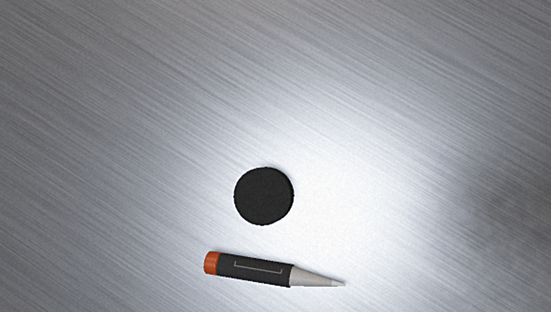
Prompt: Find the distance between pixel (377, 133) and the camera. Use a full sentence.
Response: The distance from the camera to pixel (377, 133) is 37.5 centimetres.

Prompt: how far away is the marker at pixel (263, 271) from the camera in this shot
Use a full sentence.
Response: The camera sees the marker at pixel (263, 271) at a depth of 37.7 centimetres.

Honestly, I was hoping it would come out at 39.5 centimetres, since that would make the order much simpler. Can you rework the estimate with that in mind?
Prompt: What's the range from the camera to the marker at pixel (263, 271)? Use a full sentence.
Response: The depth at the marker at pixel (263, 271) is 37.7 centimetres.

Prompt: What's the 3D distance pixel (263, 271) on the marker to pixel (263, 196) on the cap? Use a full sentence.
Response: A string stretched from pixel (263, 271) on the marker to pixel (263, 196) on the cap would measure 4.7 centimetres.

